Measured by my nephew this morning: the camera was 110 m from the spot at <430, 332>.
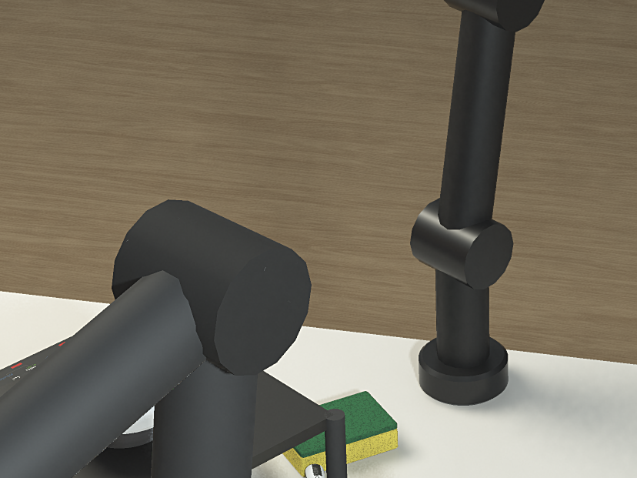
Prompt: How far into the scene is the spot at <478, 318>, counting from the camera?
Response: I'd estimate 2.85 m.

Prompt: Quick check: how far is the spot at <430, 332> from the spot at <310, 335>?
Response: About 1.55 m, straight-line.

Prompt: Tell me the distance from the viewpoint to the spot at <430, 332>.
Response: 110 m can't be right. It looks like about 4.54 m.

